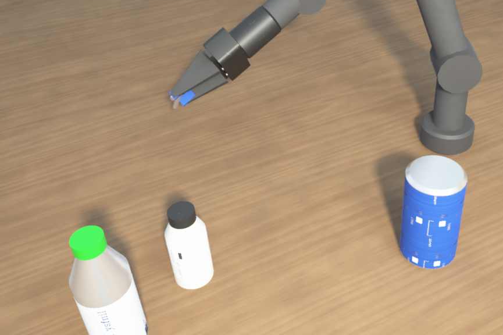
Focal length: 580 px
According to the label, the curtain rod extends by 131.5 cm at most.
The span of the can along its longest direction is 13.2 cm.
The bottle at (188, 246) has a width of 4.4 cm.
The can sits 61.8 cm from the camera.
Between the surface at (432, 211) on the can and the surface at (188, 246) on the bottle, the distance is 26.5 cm.
